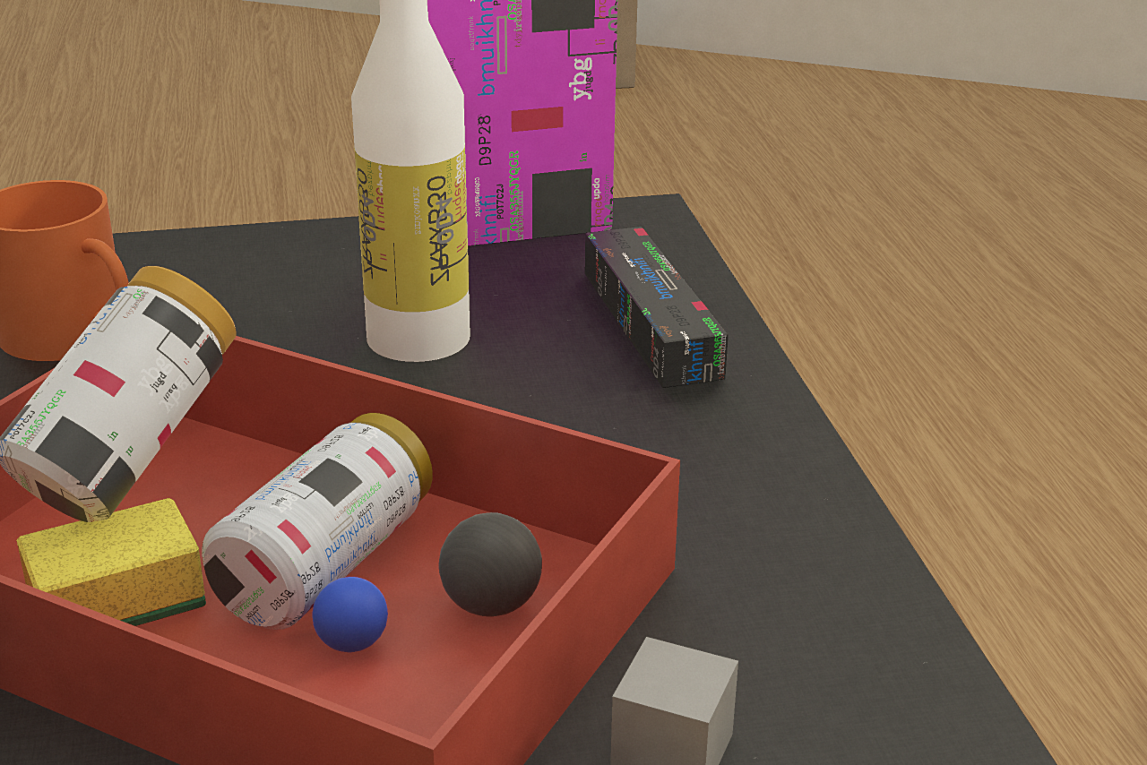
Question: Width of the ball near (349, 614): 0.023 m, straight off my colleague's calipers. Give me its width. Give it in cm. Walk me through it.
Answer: True span ≈ 2.3 cm (given)
There's nothing to calculate: the width is 2.3 cm.
